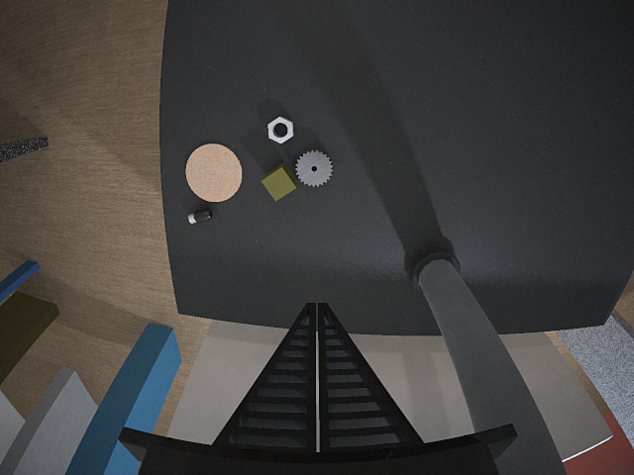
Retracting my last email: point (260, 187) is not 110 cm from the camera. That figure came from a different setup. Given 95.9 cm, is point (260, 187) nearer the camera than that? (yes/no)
Yes
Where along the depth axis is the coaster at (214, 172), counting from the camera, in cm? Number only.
42.2
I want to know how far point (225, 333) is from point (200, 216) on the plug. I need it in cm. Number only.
46.4
